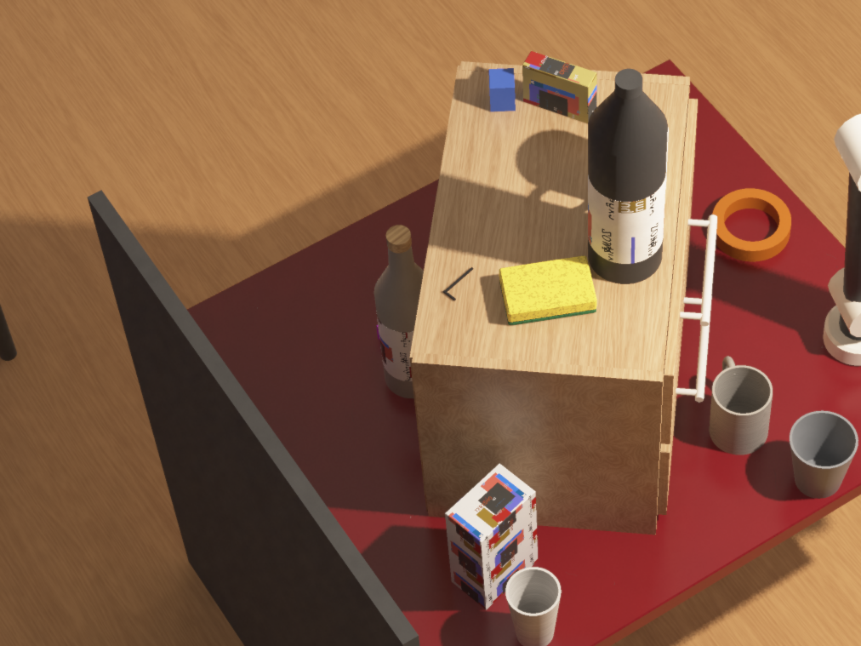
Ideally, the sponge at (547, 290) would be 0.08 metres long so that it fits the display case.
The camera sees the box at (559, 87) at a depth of 2.87 metres.
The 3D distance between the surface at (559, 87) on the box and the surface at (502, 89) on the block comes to 0.07 metres.
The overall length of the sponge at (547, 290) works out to 0.11 metres.
